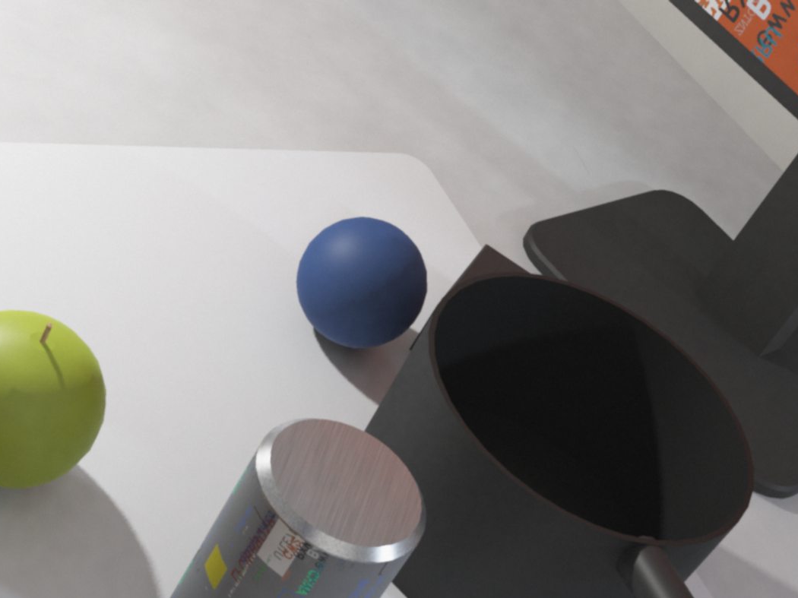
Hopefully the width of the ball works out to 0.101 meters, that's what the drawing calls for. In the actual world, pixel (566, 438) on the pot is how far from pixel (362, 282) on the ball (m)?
0.143 meters.
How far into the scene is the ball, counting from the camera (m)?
0.971 meters.
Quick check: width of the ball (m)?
0.066 meters.
